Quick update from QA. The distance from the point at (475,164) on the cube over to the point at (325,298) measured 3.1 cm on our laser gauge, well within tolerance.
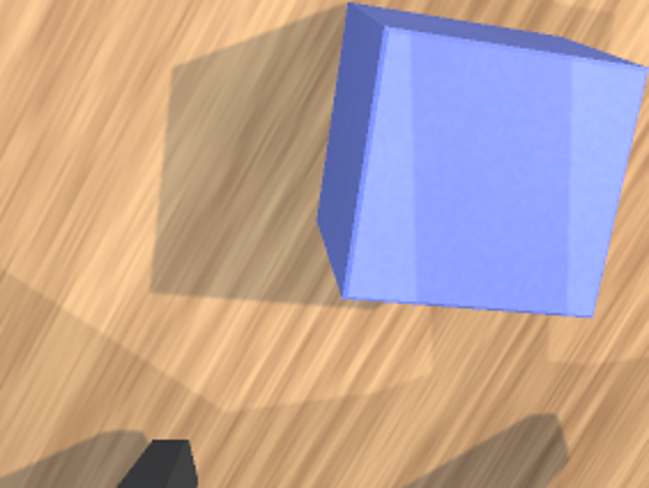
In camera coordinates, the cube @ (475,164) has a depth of 7.5 cm.
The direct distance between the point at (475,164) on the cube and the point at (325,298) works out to 3.1 cm.
